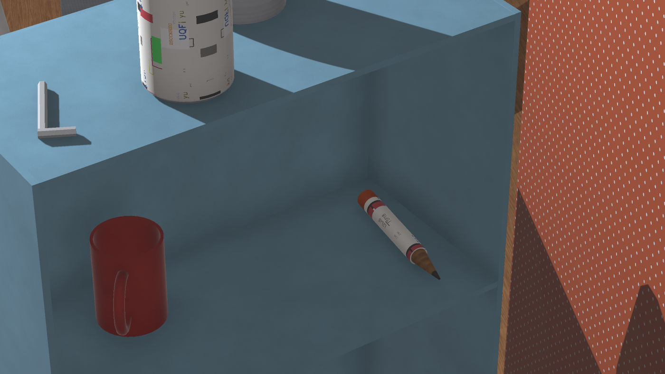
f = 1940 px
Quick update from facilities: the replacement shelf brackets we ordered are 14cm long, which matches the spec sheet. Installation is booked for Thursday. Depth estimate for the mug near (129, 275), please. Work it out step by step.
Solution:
True size ~ 10.8 cm
Opposite edges: (125, 216), (133, 336)
Size in pixels = sqrt((133 - 125)**2 + (336 - 216)**2) = 120 px
Distance from the camera = focal length * true size / size in pixels = 1940 * 10.8 / 120 = 174.6 cm
